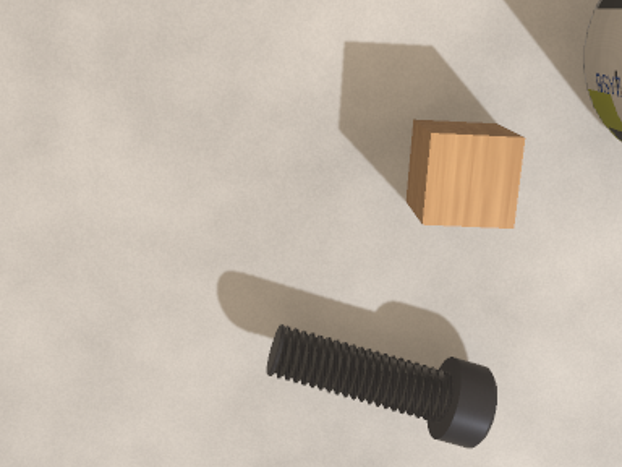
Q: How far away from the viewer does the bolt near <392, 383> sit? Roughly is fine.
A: 22 cm
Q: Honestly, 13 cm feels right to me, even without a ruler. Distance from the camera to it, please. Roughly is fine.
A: 22 cm
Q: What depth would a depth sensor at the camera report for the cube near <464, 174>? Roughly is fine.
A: 20 cm
